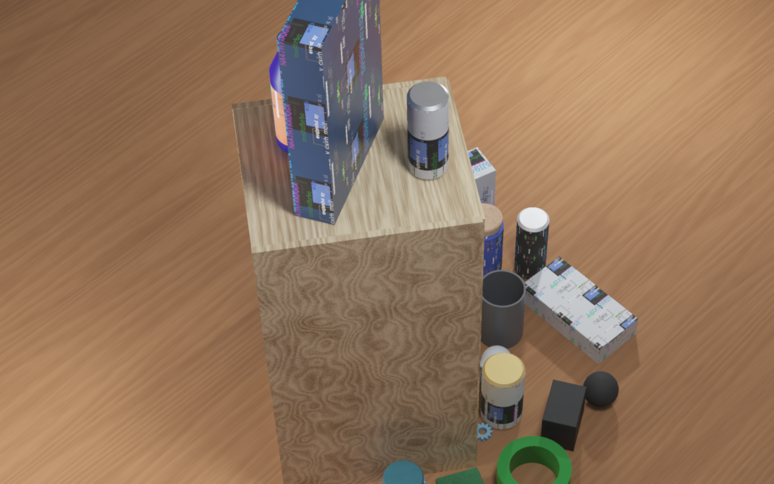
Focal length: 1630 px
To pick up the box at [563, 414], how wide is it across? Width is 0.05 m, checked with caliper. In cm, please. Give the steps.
Real size = 5.0 cm (as stated)
So the width is 5.0 cm.
